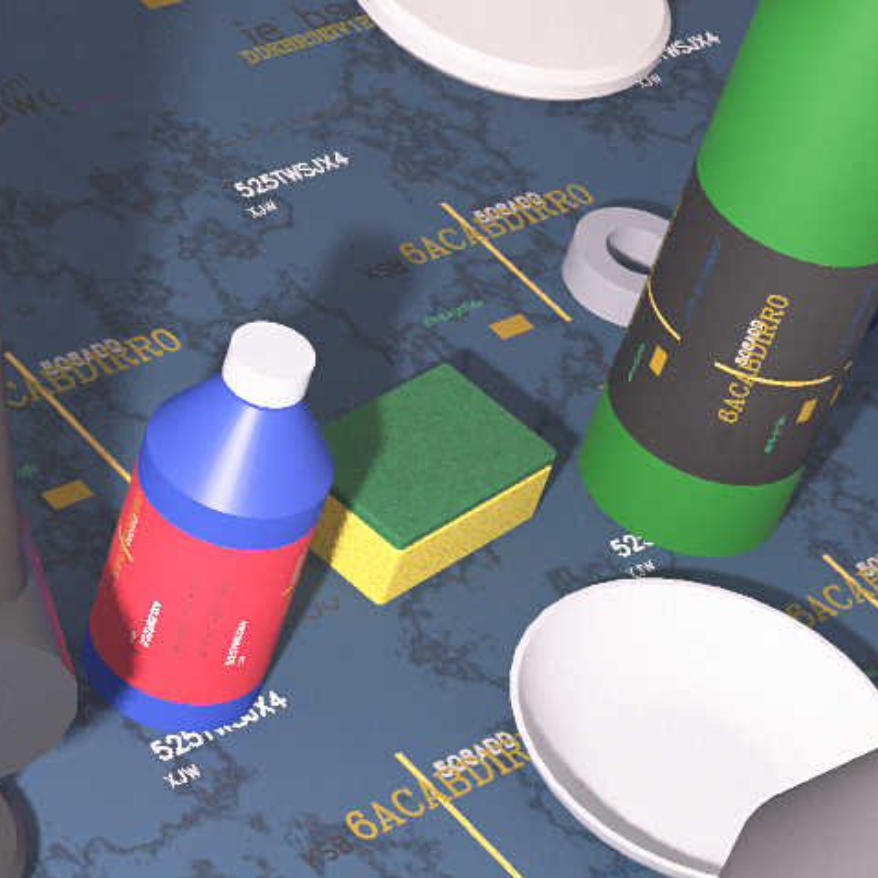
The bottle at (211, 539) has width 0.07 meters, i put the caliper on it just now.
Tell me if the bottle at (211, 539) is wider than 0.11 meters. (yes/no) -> no
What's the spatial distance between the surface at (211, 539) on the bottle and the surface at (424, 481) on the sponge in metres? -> 0.18 meters
